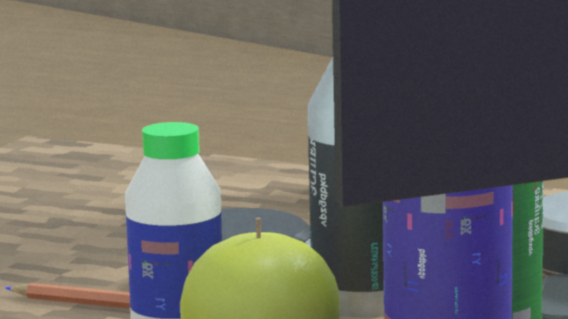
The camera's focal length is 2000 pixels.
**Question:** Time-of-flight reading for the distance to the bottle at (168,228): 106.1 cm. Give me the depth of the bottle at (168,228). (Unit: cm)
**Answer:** Using the given value, 106.1 cm.

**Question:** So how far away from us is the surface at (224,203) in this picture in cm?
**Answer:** 134.5 cm.

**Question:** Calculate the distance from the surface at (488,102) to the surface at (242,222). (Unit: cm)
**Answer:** It comes to 38.1 cm.

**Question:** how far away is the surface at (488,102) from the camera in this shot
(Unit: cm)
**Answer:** The camera is 81.7 cm from the surface at (488,102).

